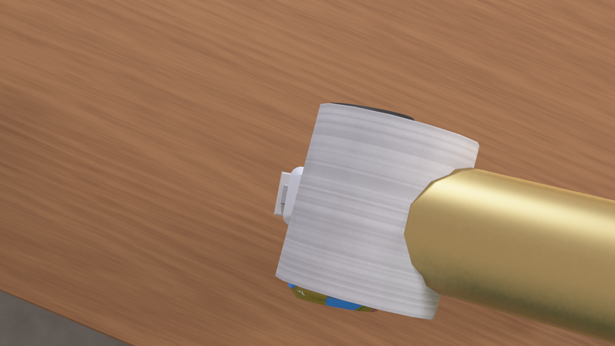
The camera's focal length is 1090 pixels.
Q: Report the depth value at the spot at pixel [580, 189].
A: 1.038 meters.
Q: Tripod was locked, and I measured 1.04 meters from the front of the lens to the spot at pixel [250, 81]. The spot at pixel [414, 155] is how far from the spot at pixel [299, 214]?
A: 0.063 meters.
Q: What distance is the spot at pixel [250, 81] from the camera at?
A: 1.04 meters.
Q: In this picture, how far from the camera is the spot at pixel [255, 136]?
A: 1.039 meters.
